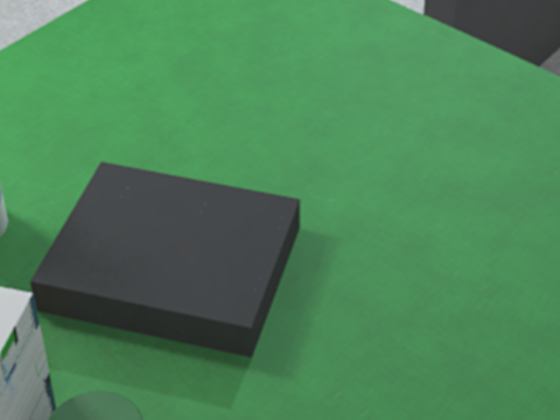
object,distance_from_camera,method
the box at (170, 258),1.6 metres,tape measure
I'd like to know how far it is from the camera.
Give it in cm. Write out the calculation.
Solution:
Depth ≈ 160.0 cm (as stated)
So the depth is 160.0 cm.
